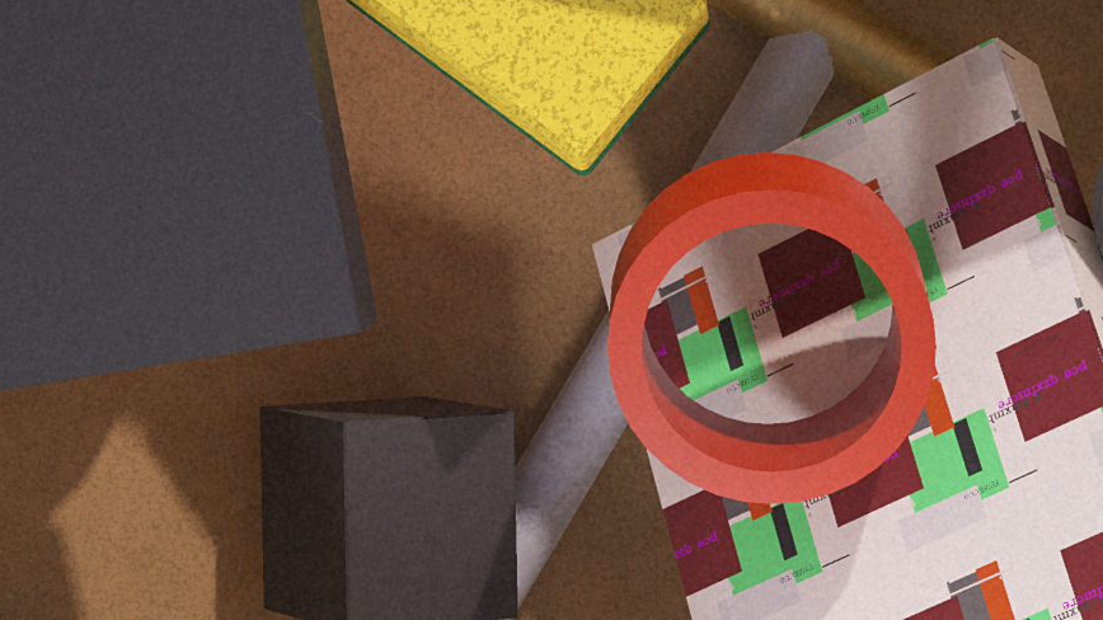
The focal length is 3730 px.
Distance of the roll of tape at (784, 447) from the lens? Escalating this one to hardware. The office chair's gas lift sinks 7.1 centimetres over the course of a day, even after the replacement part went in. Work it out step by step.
Actual span ≈ 9.5 cm
Edge pixels: (608, 343), (932, 313)
Span in pixels = √((932 - 608)² + (343 - 313)²) = 325 px
Distance = focal length × actual span / span in pixels = 3730 × 9.5 / 325 = 109.0 cm
